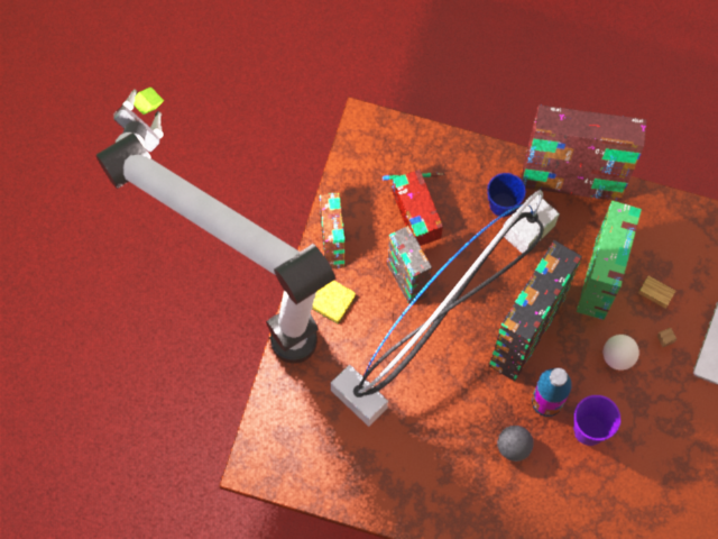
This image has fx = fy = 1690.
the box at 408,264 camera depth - 3.09 meters.
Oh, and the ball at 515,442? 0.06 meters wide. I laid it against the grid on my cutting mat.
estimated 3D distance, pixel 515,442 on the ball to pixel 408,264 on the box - 0.36 meters.
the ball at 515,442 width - 0.06 meters.
